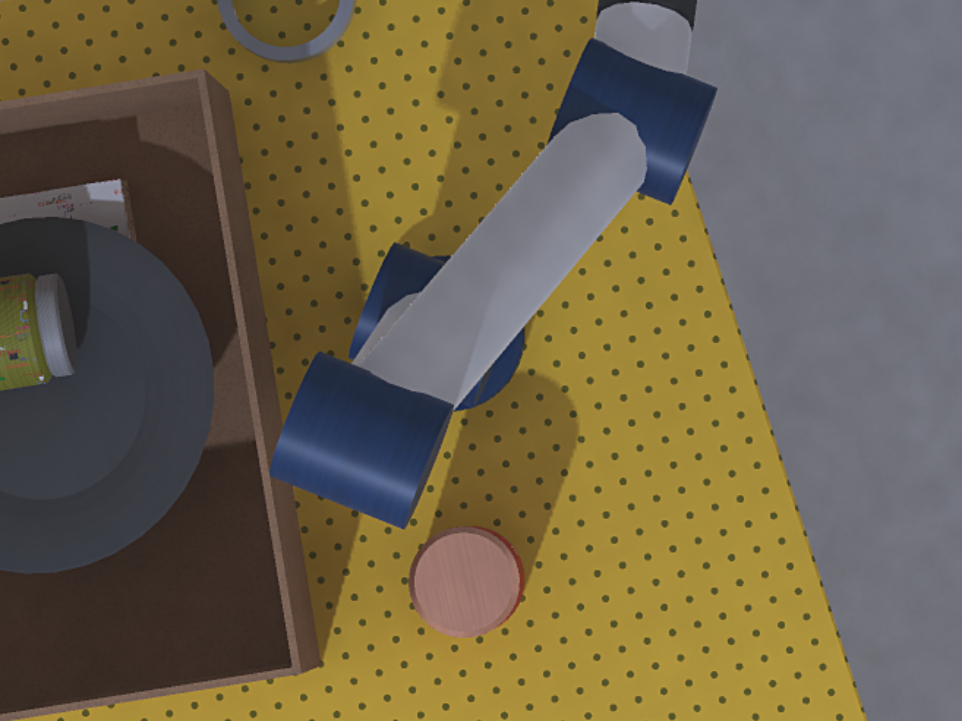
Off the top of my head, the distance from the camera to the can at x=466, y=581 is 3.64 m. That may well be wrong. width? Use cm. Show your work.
Depth ≈ 322.8 cm
Edge pixels: (409, 581), (523, 581)
Span in pixels = 523 - 409 = 114 px
Focal length ≈ 4850 px
Physical span = depth · span in pixels / focal length = 322.8 · 114 / 4850 = 7.6 cm
